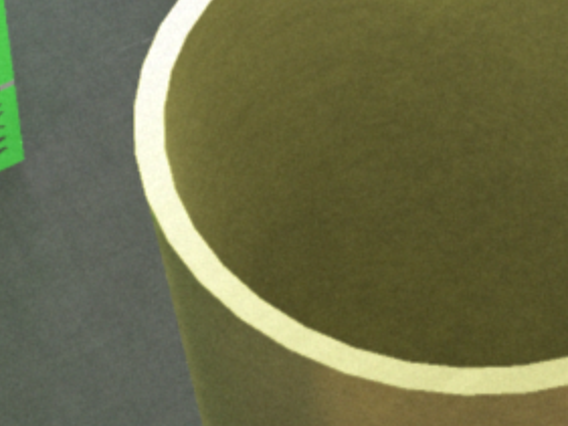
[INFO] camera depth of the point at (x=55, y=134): 36 cm
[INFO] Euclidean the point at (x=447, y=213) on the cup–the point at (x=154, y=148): 7 cm
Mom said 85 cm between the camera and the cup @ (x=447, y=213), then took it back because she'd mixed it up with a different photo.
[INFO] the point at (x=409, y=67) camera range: 28 cm
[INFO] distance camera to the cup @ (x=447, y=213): 30 cm
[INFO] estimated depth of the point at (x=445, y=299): 31 cm
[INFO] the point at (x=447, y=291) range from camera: 31 cm
